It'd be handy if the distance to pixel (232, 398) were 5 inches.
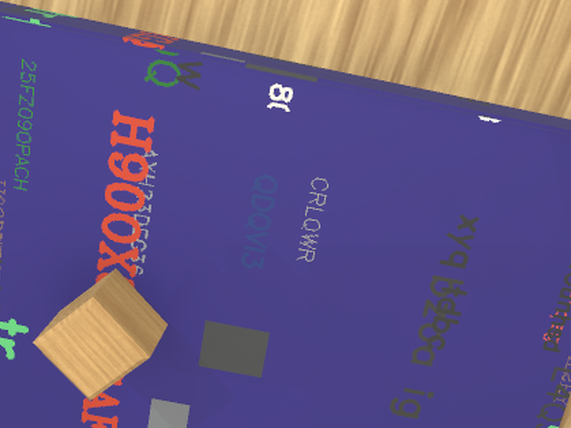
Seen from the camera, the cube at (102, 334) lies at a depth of 8 inches.
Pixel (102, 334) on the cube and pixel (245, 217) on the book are 2 inches apart.
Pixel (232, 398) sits 9 inches from the camera.
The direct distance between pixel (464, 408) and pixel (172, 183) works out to 4 inches.
